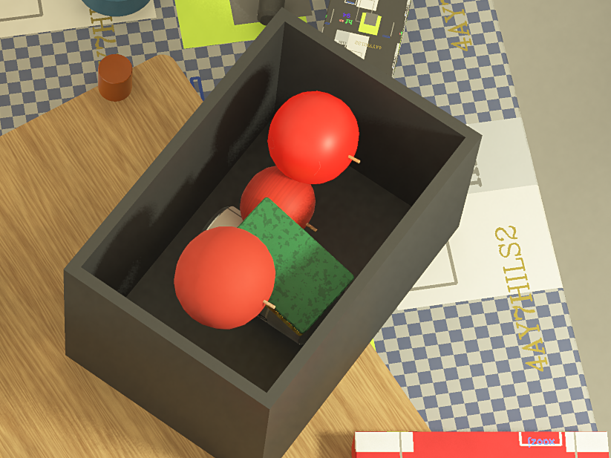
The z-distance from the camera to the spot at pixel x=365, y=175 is 253 cm.
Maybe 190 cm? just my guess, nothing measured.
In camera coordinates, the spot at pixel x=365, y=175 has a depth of 253 cm.
